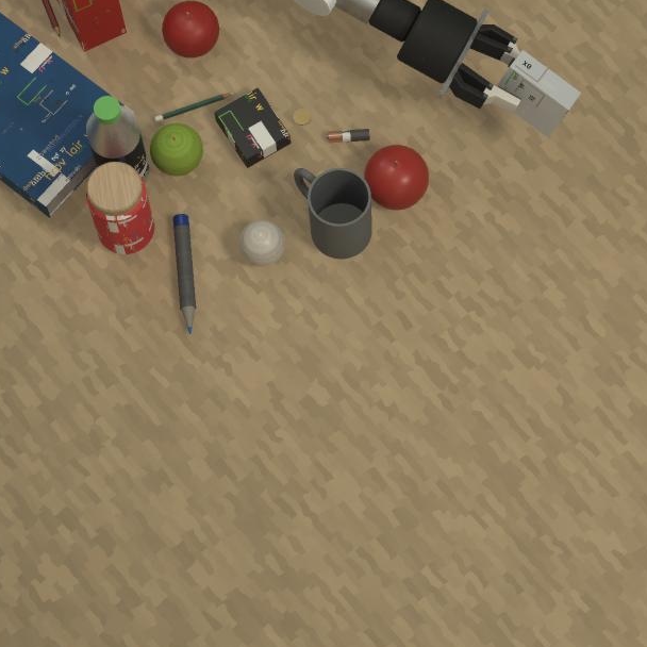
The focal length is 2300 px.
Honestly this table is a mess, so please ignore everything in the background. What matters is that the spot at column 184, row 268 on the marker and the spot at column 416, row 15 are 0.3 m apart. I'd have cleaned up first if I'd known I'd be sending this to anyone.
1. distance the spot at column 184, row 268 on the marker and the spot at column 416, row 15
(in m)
0.3 m
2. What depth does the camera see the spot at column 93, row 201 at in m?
approx. 1.9 m
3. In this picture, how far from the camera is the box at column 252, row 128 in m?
approx. 2 m
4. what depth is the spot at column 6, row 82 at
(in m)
approx. 2 m
